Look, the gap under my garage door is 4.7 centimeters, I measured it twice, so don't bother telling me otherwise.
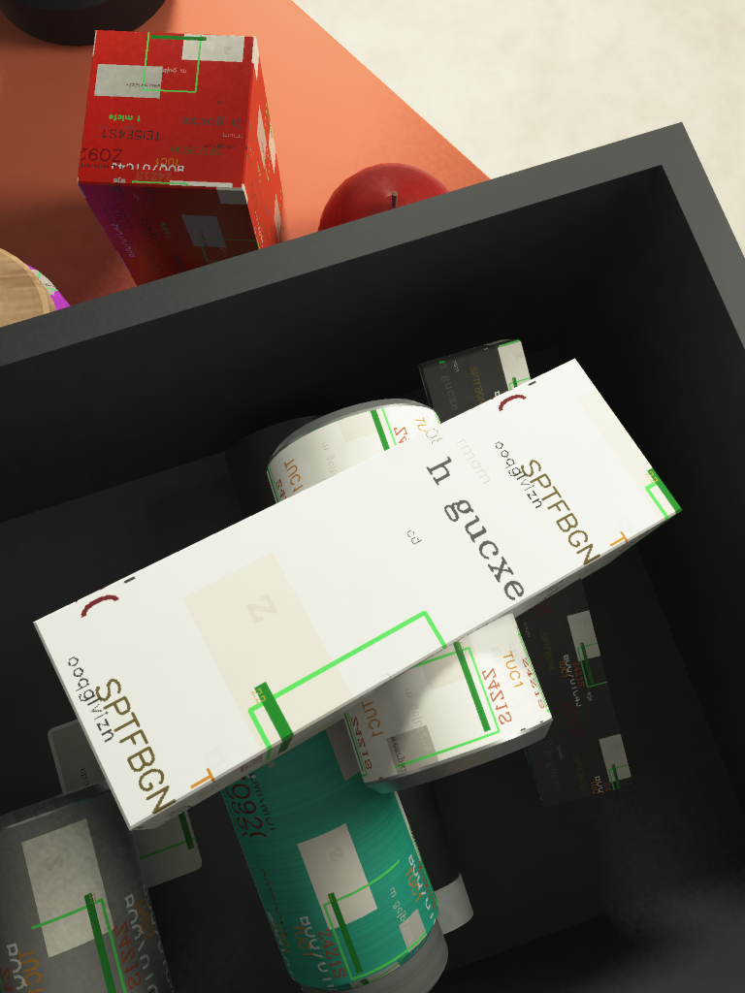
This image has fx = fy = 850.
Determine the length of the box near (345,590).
Roughly 19.6 centimeters.
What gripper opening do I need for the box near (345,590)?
Roughly 6.4 centimeters.
